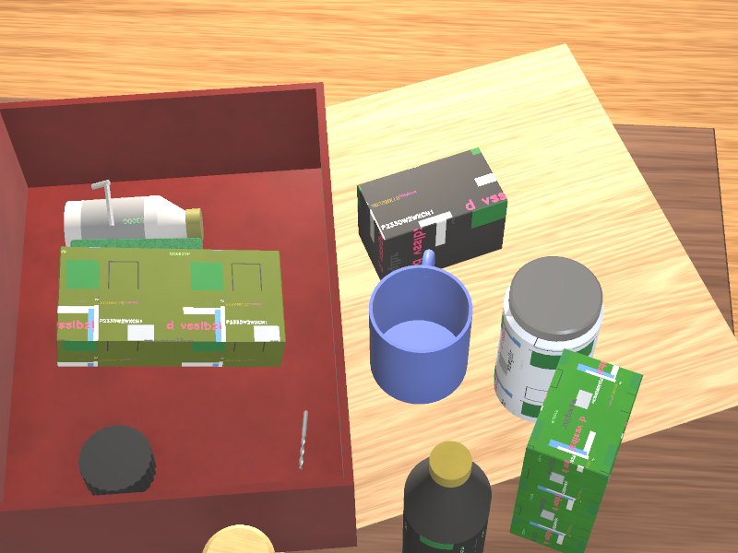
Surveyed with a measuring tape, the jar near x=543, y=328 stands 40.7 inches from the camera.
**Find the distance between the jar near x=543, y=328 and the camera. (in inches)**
40.7 inches.

